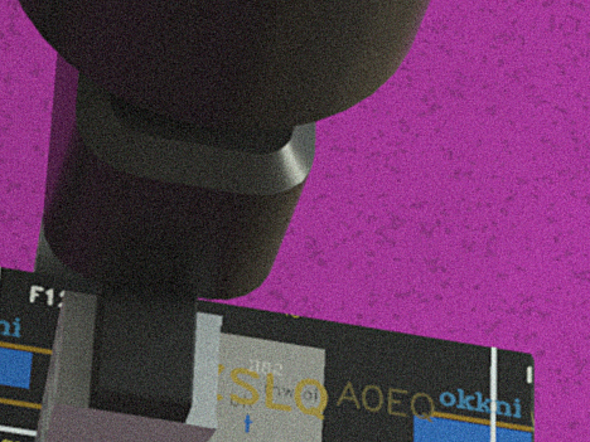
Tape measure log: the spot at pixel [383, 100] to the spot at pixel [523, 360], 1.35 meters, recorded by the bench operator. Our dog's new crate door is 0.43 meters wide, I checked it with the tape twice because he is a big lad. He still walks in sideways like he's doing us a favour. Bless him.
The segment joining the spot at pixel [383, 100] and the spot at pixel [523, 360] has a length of 1.35 meters.
